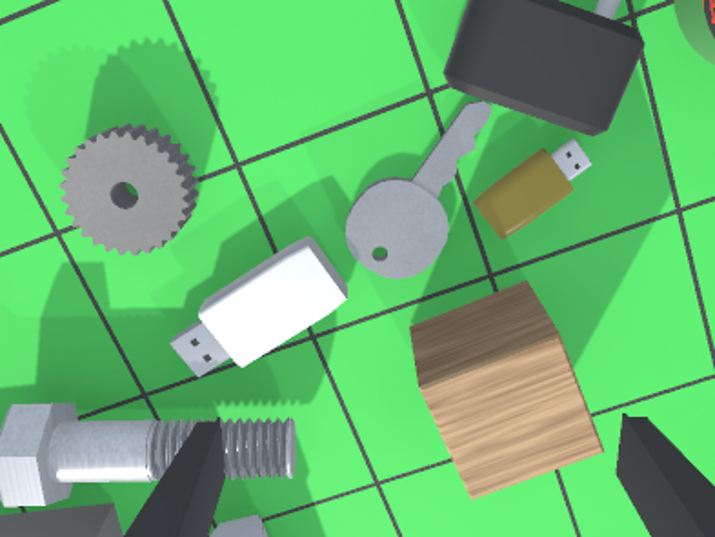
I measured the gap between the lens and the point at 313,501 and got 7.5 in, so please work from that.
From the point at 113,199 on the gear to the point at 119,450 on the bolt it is 2.3 in.
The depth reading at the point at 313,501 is 7.5 in.
